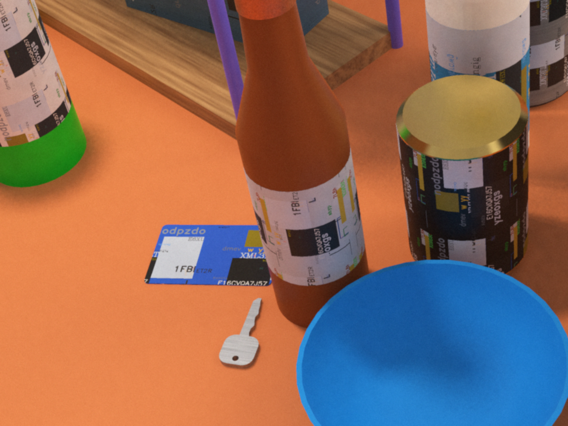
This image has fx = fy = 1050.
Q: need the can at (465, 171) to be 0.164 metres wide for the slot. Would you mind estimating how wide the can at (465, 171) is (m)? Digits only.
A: 0.072
